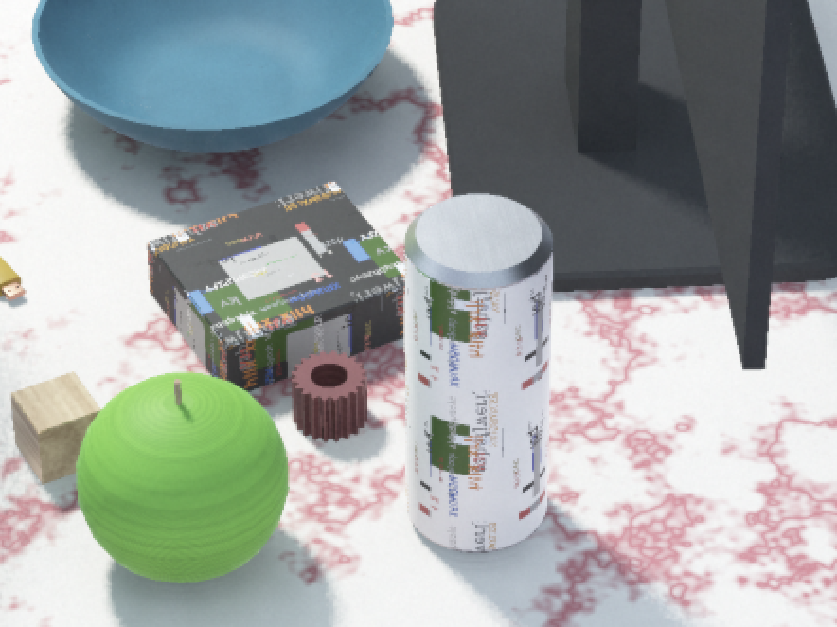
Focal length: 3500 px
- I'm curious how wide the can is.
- 0.05 meters
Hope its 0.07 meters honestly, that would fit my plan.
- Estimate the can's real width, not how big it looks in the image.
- 0.05 meters
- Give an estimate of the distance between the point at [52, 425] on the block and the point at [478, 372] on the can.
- 0.18 meters
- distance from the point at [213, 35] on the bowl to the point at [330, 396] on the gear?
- 0.27 meters
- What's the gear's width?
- 0.03 meters
